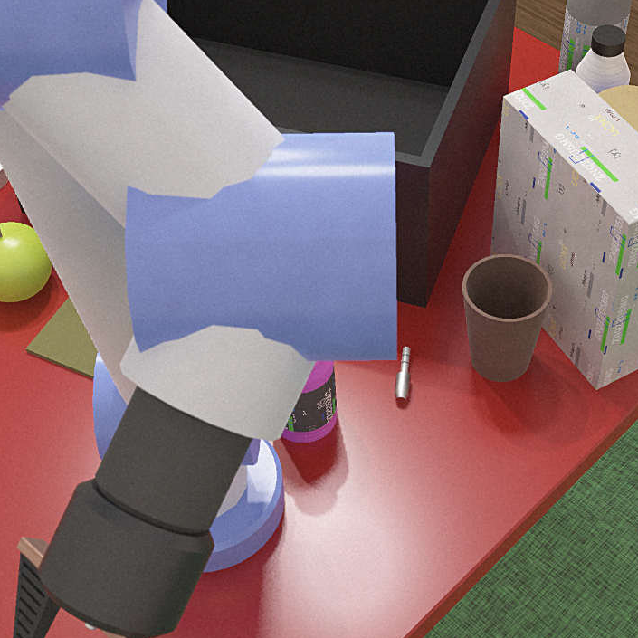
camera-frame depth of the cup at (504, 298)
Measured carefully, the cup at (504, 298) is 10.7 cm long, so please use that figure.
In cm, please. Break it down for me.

Physical span = 10.7 cm (from the question)
Edge pixels: (507, 254), (507, 381)
Span in pixels = 381 - 254 = 127 px
Focal length ≈ 1250 px
Distance from the camera = focal length * physical span / span in pixels = 1250 * 10.7 / 127 = 105.3 cm
